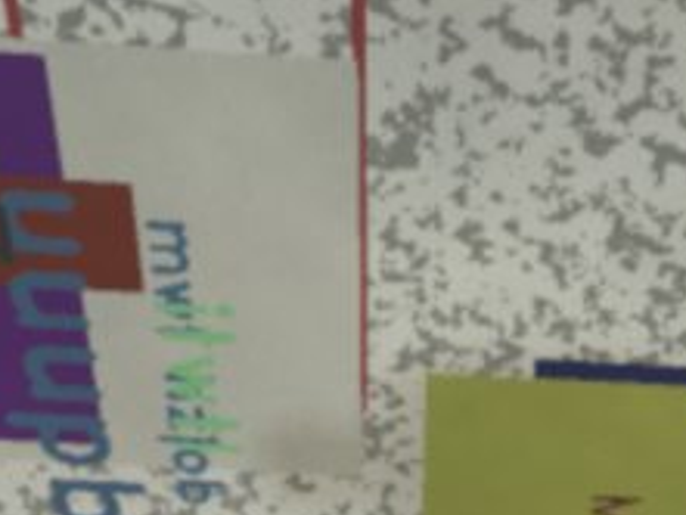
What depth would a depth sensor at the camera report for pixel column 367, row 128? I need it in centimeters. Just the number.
15.8
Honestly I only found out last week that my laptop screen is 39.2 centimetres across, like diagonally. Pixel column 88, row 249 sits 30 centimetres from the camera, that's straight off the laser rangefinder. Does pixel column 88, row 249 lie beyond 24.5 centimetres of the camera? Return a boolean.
True
